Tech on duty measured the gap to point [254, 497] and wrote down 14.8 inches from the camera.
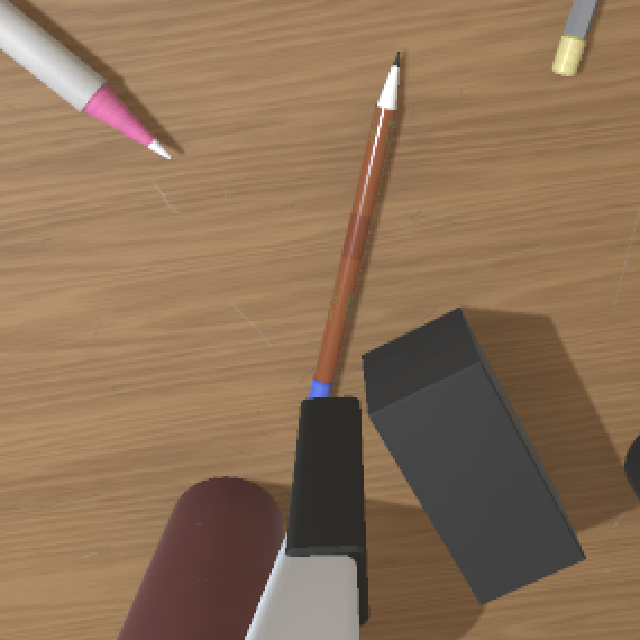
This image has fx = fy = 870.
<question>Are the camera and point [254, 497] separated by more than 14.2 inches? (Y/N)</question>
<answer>Y.</answer>
